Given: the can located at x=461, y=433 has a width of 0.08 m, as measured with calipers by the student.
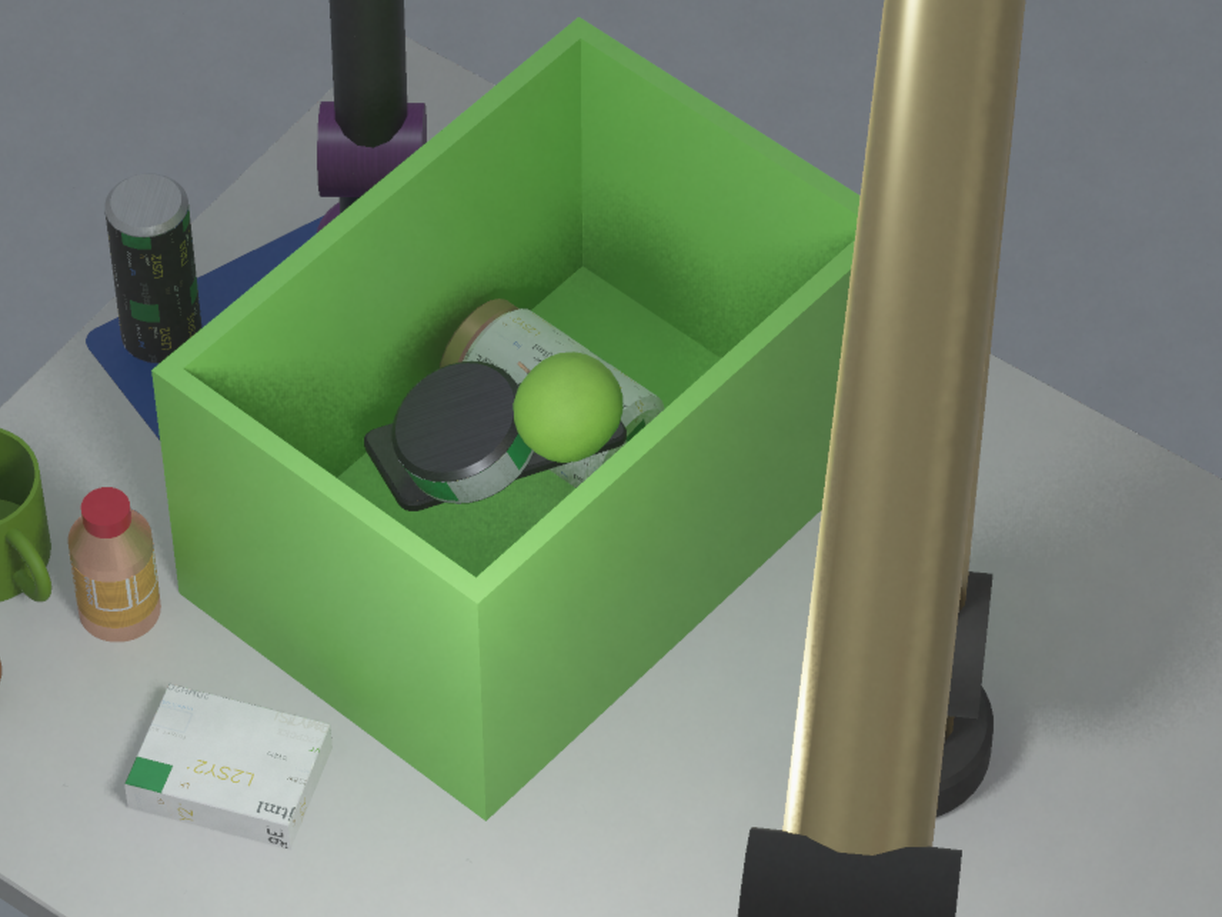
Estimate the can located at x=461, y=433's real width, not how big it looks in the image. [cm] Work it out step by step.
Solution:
Real size ≈ 8.0 cm (your figure)
Answer: 8.0 cm
